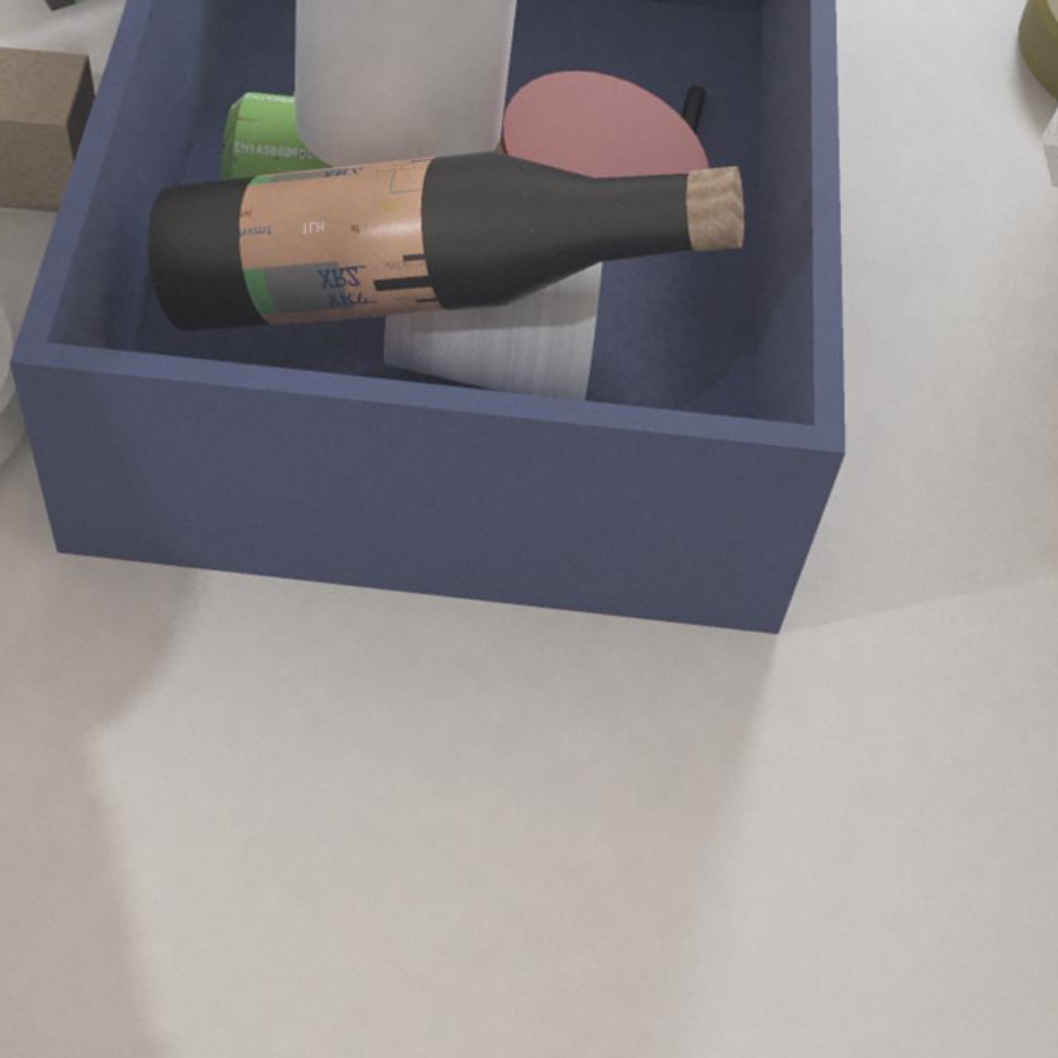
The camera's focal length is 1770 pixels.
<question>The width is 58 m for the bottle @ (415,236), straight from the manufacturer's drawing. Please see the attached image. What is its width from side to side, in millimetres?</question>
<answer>I think there's been a mix-up: it looks like 58 millimetres, not 58 m.</answer>
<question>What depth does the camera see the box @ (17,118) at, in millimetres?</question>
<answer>798 millimetres</answer>
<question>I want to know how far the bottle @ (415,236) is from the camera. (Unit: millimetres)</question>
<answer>674 millimetres</answer>
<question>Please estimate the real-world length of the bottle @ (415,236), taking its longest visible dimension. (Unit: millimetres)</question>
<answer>235 millimetres</answer>
